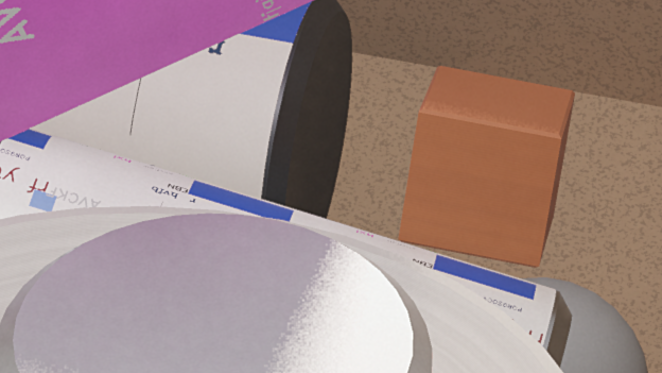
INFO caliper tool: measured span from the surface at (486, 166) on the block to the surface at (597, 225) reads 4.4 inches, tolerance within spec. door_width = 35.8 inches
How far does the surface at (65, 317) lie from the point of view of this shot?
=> The camera is 25 inches from the surface at (65, 317).
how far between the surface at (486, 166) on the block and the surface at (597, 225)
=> I'll go with the given 4.4 inches.
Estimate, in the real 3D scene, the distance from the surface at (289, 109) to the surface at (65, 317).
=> I get 5.4 inches.
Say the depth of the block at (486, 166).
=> That's 28 inches.
